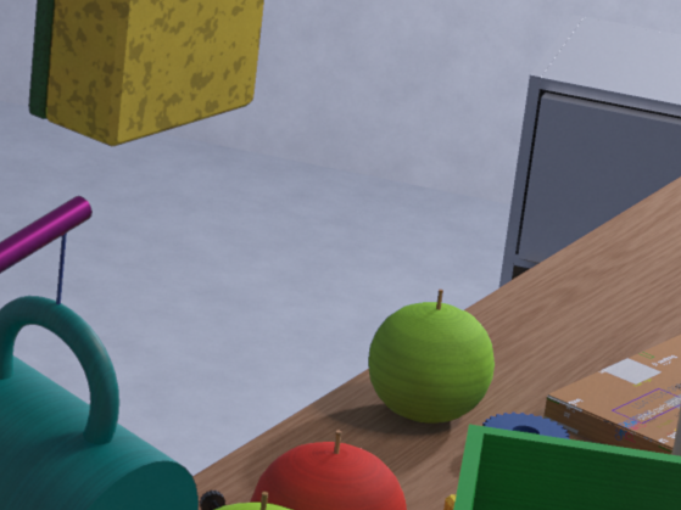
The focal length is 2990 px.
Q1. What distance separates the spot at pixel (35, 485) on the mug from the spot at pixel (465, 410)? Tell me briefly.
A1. About 50.9 cm apart.

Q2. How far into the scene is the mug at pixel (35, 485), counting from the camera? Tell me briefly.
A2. Close to 98.1 cm.

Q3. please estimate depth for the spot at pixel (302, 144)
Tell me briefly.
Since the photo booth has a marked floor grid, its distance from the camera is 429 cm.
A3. It's 429 cm, as stated.

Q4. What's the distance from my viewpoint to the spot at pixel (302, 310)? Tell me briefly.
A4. The depth is 380 cm.

